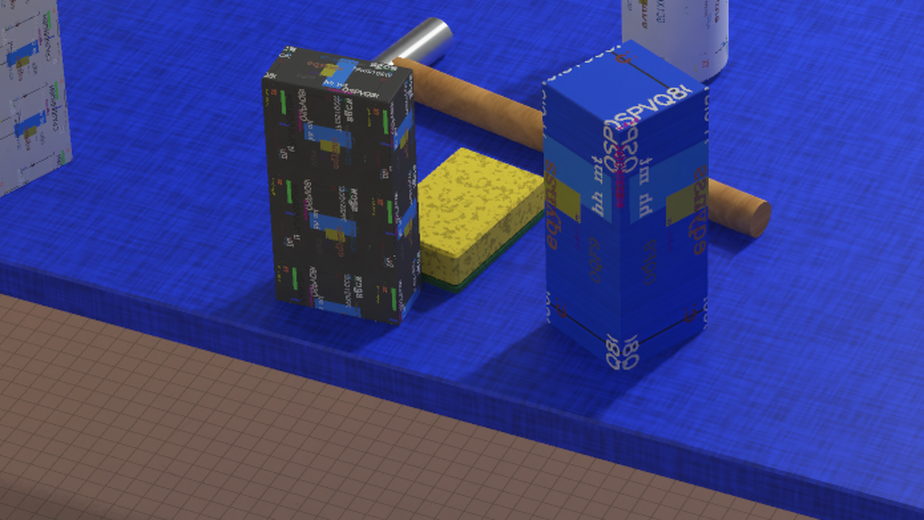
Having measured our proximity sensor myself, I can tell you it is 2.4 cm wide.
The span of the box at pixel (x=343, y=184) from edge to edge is 9 cm.
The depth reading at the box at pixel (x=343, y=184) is 251 cm.
